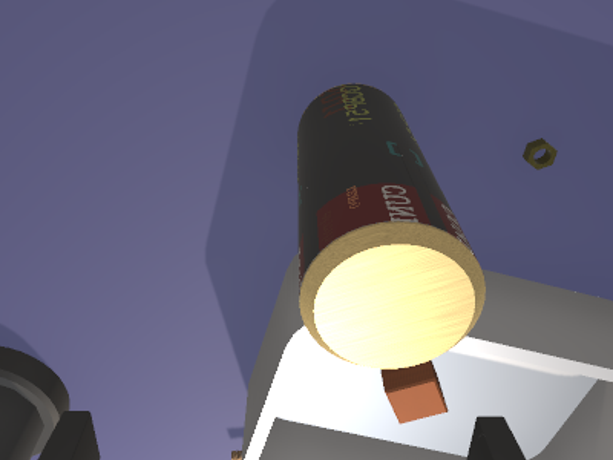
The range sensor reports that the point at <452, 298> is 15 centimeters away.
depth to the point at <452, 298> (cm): 15
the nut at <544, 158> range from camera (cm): 27
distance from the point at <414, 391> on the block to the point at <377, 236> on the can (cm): 19.9
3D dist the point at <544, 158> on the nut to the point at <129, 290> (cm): 23.7
